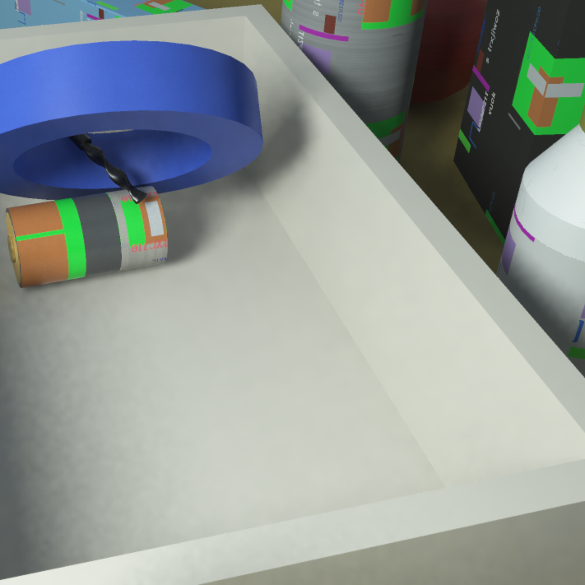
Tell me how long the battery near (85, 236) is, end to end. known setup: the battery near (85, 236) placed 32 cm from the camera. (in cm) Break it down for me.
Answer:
Depth = 32.0 cm (as stated)
Opposite edges: (9, 248), (165, 222)
Apparent span = sqrt((165 - 9)**2 + (248 - 222)**2) = 158 px
Focal length ~ 990 px
Real span = depth * apparent span / focal length = 32.0 * 158 / 990 = 5.1 cm
